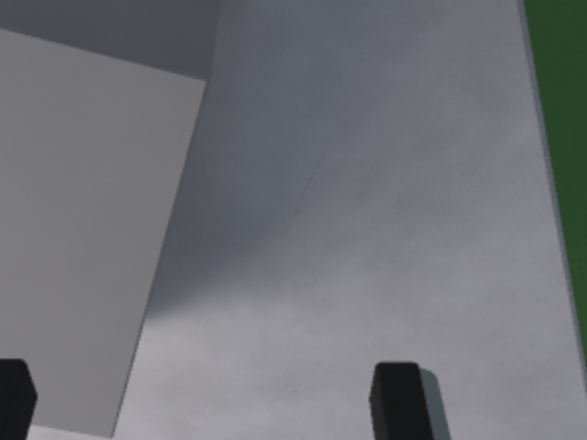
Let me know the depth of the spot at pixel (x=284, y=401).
I'd say 30.9 centimeters.
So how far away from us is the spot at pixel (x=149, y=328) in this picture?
About 27.6 centimeters from the camera.
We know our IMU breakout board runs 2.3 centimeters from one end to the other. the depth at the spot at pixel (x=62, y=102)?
Approximately 15.1 centimeters.
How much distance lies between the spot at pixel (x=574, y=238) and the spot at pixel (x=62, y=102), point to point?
Somewhere around 105.5 centimeters.
